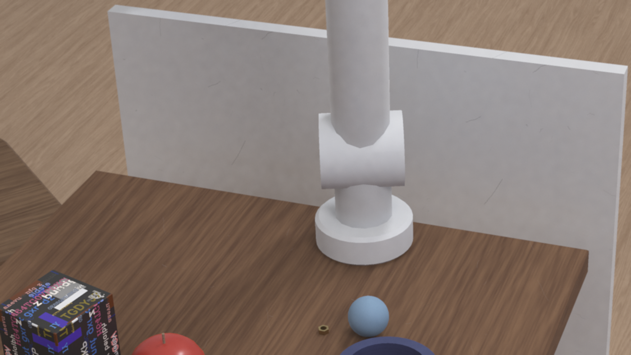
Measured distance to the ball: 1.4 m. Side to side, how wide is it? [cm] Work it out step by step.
Distance from the camera ≈ 140.0 cm (given)
Opposite edges: (348, 316), (388, 316)
Size in pixels = 388 - 348 = 40 px
Focal length ≈ 1500 px
Real size = distance from the camera × size in pixels / focal length = 140.0 × 40 / 1500 = 3.7 cm
